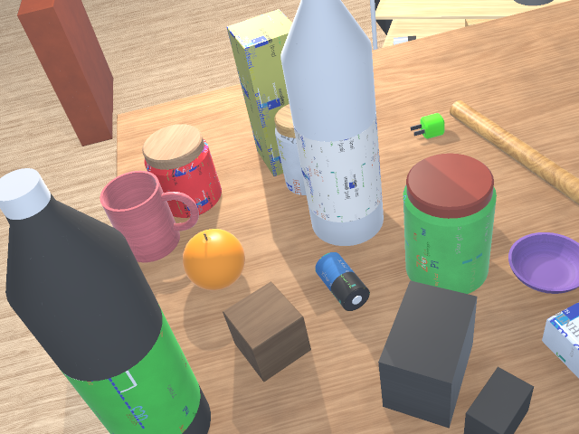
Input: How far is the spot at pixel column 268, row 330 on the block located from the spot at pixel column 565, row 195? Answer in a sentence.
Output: It comes to 39 cm.
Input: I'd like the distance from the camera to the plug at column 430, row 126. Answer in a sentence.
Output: It's about 81 cm away.
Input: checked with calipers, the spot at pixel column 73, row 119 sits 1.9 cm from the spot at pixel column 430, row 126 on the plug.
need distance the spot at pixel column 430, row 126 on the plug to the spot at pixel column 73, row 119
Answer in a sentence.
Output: 1.9 cm can't be right. It looks like about 151.5 cm.
